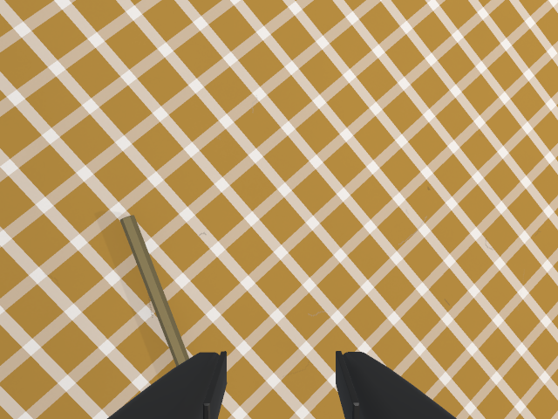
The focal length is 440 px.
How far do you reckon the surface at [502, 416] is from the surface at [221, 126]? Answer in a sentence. Measured in 3D, the distance from the surface at [502, 416] to the surface at [221, 126] is 6.8 in.
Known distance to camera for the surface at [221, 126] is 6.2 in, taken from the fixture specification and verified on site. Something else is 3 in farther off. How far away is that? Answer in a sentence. Going by the figure you gave, it's 9.2 in.
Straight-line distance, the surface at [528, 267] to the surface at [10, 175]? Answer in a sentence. The distance from the surface at [528, 267] to the surface at [10, 175] is 7.8 in.
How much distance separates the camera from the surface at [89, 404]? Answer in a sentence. The range from the camera to the surface at [89, 404] is 5.7 in.
